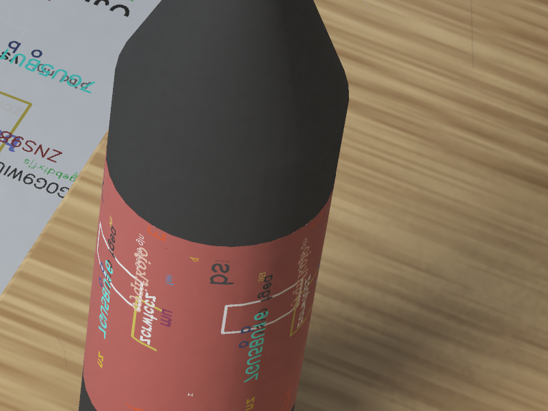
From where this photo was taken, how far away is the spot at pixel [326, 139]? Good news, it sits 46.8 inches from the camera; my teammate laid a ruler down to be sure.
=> 46.8 inches.
